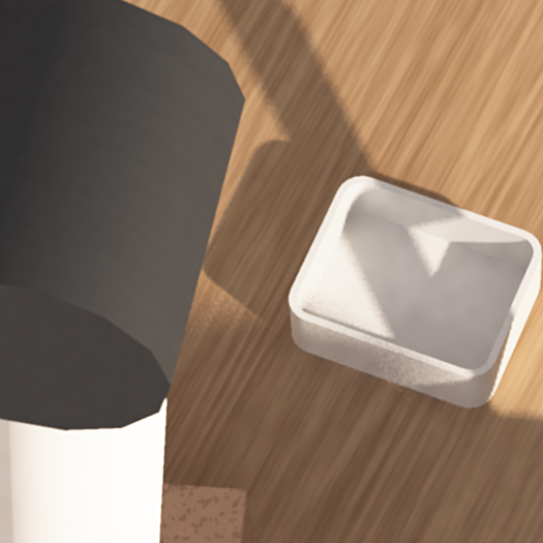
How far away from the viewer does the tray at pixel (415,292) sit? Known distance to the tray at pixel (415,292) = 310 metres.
That 310 metres doesn't fit this picture. I'd estimate 1.58 metres.

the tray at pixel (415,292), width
Close to 0.1 metres.

